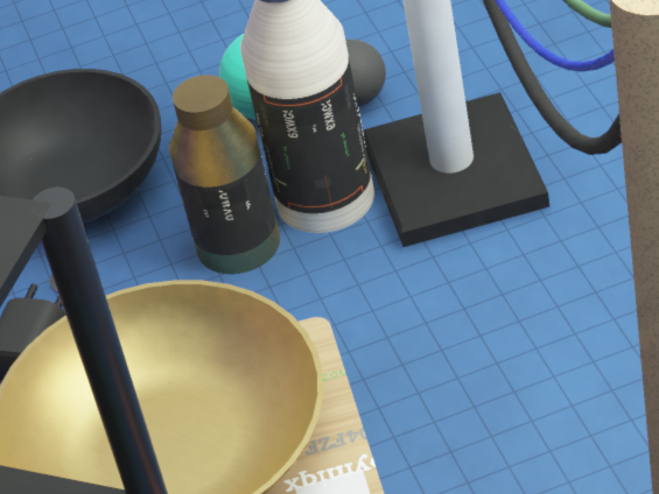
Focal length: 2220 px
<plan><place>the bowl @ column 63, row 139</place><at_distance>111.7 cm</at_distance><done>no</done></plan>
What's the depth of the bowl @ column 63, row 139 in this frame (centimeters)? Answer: 131.8 cm
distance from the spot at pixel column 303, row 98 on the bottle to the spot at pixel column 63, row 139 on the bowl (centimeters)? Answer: 20.9 cm
